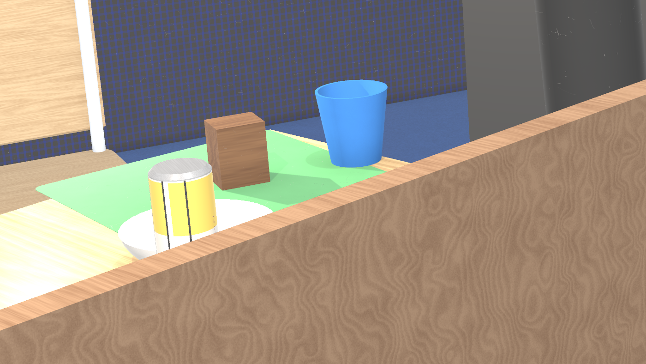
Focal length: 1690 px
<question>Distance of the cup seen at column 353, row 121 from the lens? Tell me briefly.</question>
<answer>About 178 centimeters.</answer>
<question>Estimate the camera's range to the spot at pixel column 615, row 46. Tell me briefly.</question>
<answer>127 centimeters, roughly.</answer>
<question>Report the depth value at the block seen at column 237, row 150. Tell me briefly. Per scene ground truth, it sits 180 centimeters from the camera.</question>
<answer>180 centimeters from the camera.</answer>
